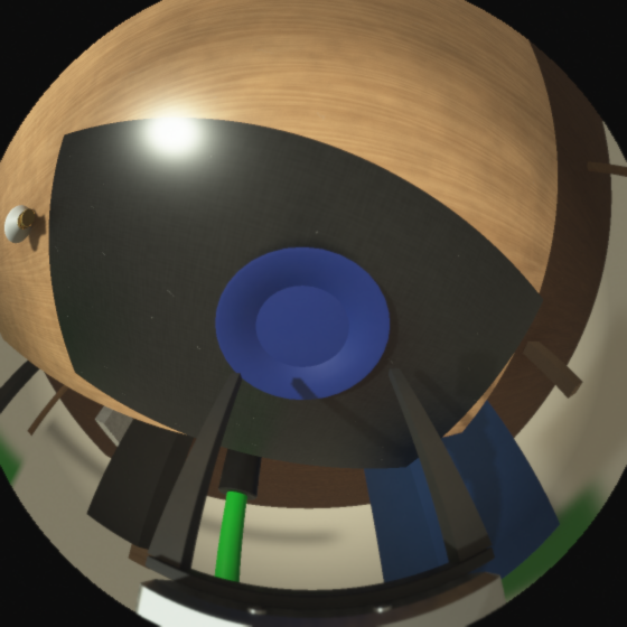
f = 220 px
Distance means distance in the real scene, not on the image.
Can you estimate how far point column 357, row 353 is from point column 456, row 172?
Approximately 7.1 inches.
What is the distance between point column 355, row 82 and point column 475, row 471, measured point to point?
Approximately 47.9 inches.
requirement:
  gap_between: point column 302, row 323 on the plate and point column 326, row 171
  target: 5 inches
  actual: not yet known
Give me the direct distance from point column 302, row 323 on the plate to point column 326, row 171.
Approximately 4.6 inches.
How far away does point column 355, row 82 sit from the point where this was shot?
Approximately 3.7 inches.
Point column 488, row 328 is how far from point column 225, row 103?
Approximately 13.2 inches.
